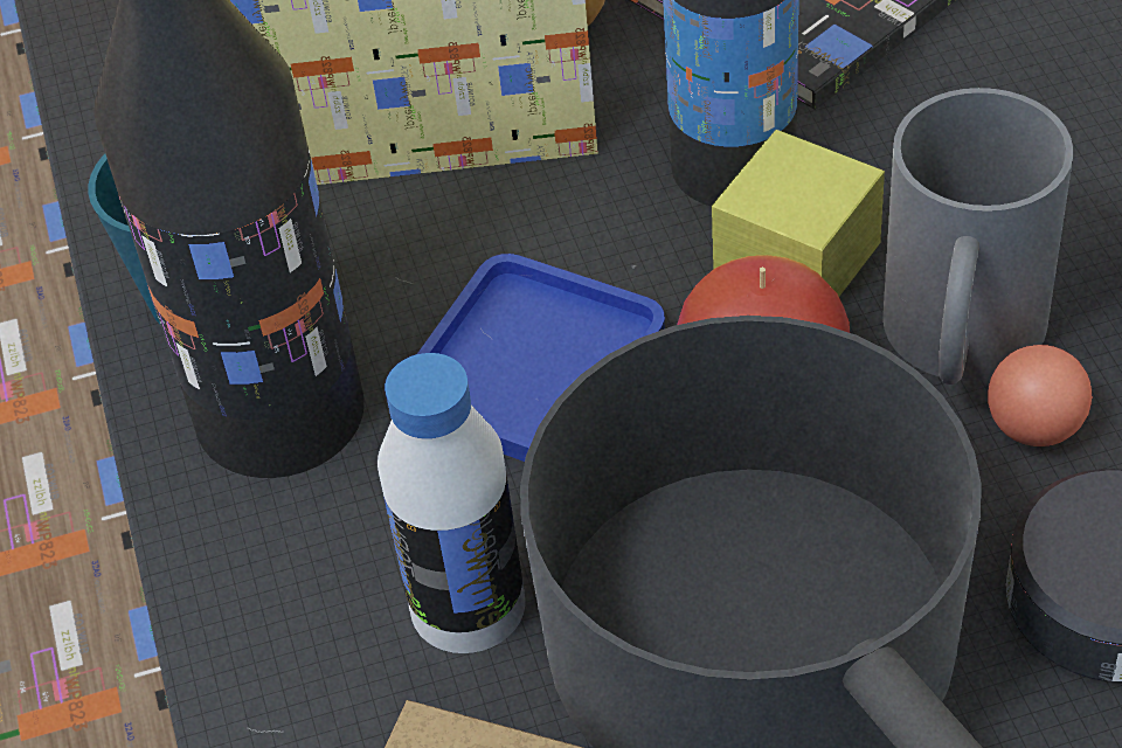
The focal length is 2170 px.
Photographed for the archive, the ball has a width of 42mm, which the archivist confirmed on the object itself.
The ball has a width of 42mm.
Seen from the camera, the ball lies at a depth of 898mm.
